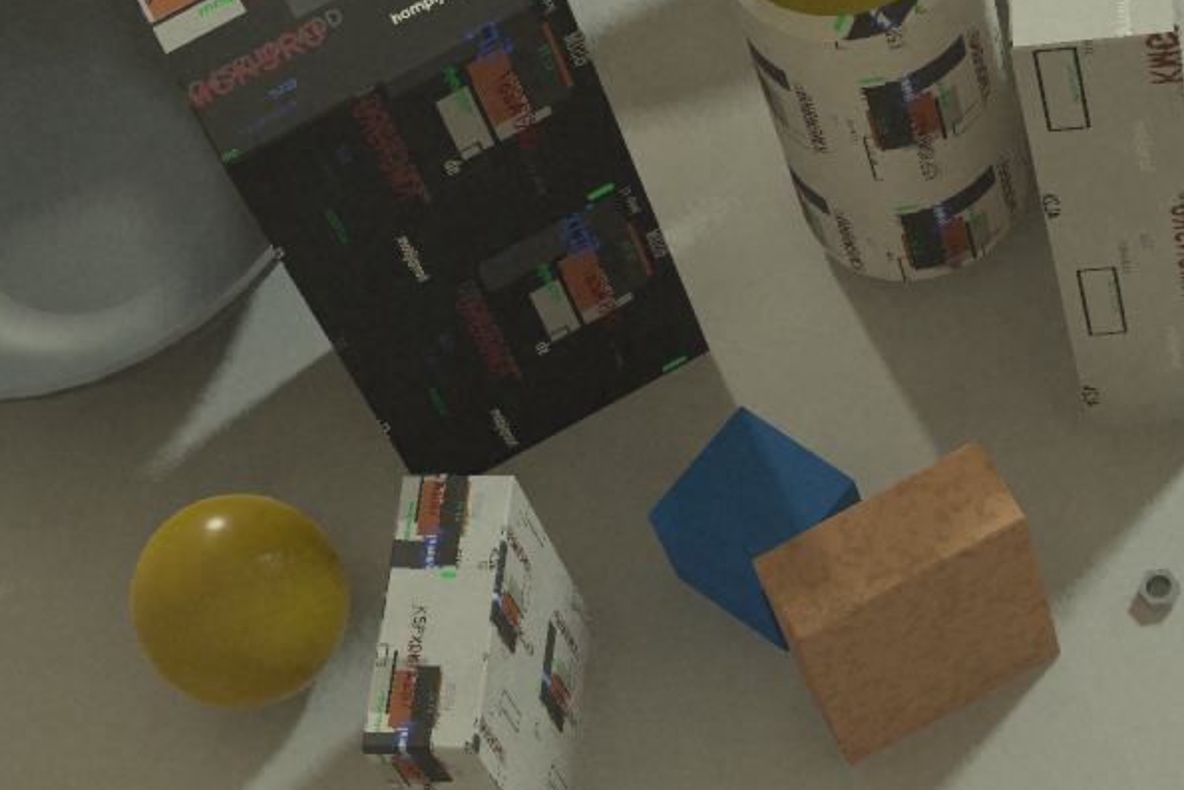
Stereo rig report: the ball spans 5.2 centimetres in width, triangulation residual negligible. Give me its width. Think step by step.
Real size ~ 5.2 cm (your figure)
Answer: 5.2 cm
